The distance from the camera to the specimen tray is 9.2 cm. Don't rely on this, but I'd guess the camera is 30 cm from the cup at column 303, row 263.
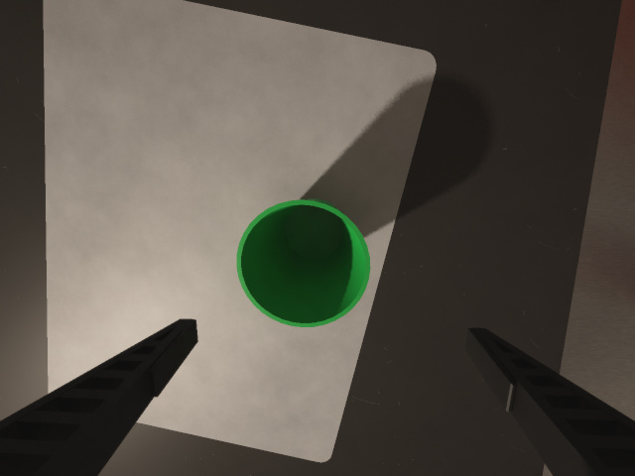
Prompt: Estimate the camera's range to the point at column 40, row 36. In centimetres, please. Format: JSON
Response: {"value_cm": 28}

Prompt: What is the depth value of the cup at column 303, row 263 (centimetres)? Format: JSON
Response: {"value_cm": 29.8}

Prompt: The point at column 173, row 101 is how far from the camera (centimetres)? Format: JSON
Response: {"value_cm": 28.6}

